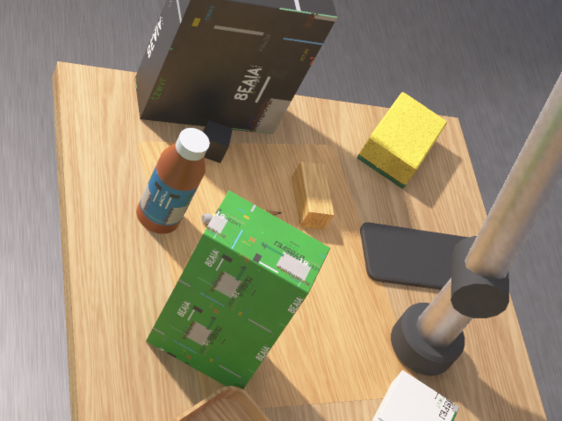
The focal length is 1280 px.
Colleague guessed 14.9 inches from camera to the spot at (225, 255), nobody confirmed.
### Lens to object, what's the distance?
~43.2 inches

